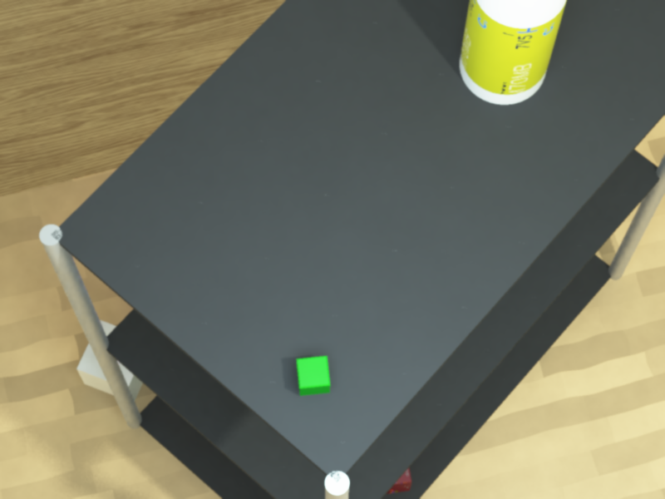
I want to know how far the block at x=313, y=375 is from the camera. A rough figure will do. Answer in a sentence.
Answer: The block at x=313, y=375 sits 41 inches from the camera.
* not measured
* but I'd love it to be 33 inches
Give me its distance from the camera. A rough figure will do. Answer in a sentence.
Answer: Seen from the camera, the block at x=313, y=375 lies at a depth of 41 inches.
